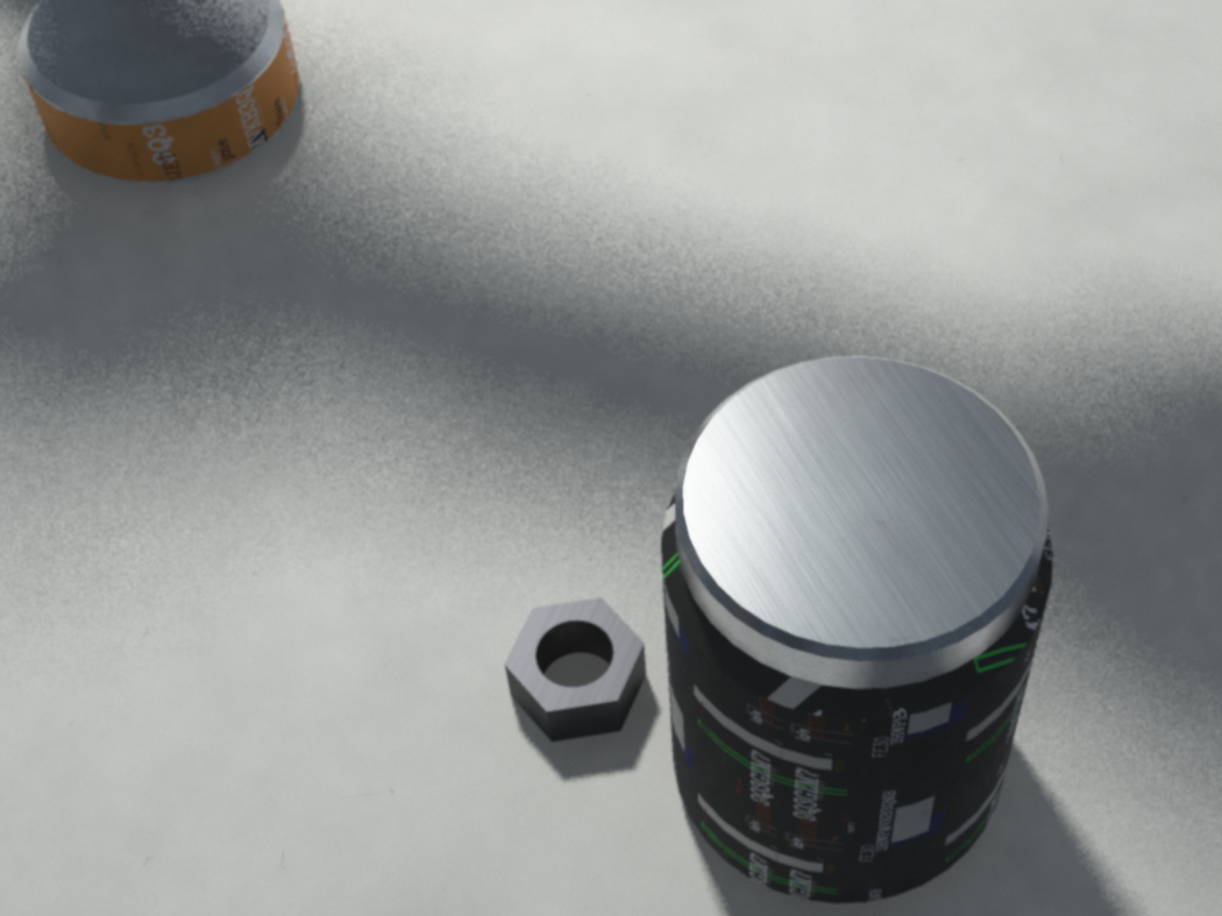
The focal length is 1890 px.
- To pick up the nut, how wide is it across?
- approximately 3.6 centimeters
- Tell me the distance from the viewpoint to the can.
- approximately 59.8 centimeters
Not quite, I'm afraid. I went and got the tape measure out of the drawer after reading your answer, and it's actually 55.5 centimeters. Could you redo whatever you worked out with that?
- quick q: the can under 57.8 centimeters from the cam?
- yes
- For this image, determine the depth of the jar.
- approximately 35.7 centimeters
